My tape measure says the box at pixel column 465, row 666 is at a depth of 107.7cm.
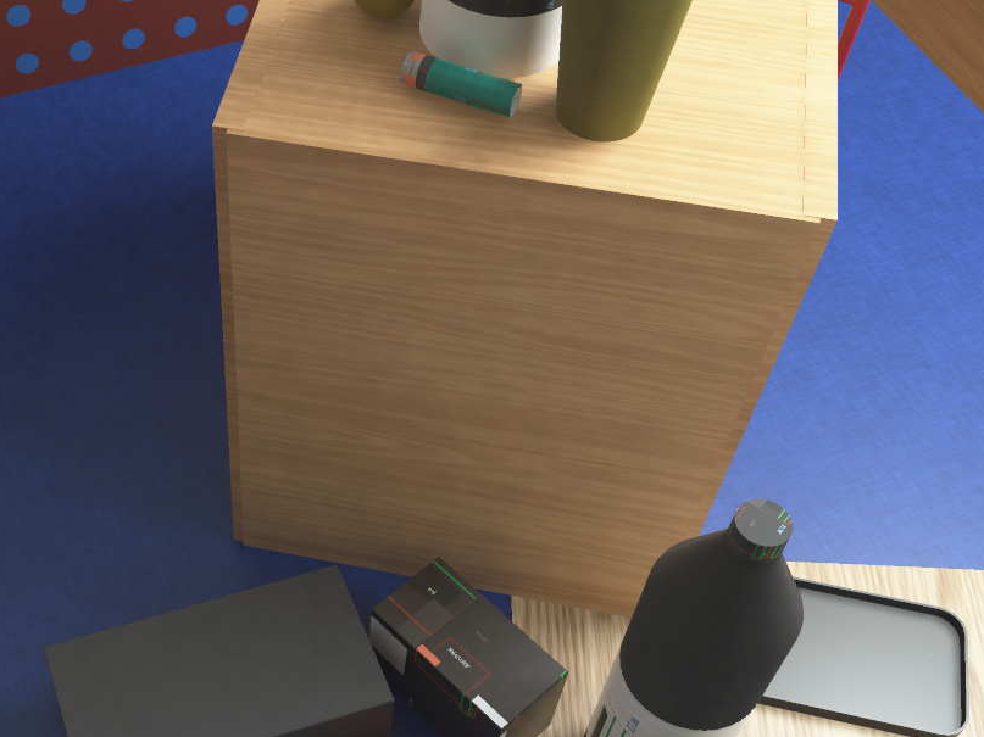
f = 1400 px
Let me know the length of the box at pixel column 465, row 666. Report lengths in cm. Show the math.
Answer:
Distance from the camera = 107.7 cm (your figure)
Edge pixels: (390, 594), (537, 736)
Size in the image = √((537 − 390)² + (736 − 594)²) = 204 px
Physical size = distance from the camera × size in the image / focal length = 107.7 × 204 / 1400 = 15.7 cm
